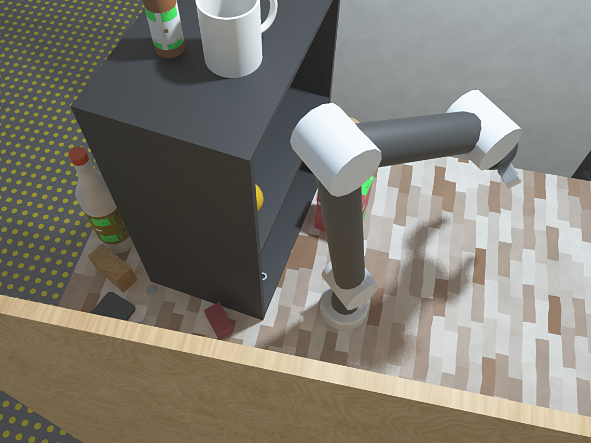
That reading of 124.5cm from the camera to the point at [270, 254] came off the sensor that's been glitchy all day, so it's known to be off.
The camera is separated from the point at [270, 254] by 124.7cm.
